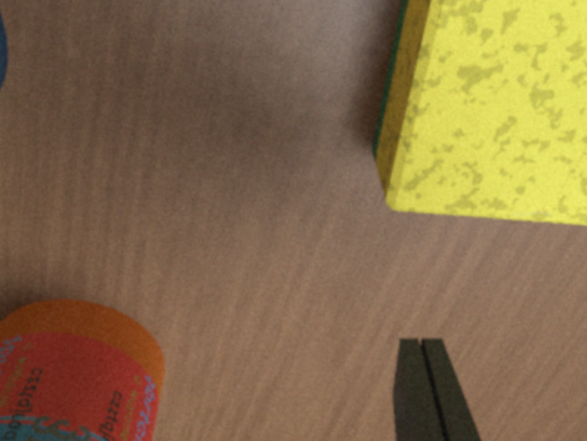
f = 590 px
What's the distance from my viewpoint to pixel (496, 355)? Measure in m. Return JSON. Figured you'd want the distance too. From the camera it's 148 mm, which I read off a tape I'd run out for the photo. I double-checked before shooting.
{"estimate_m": 0.148}

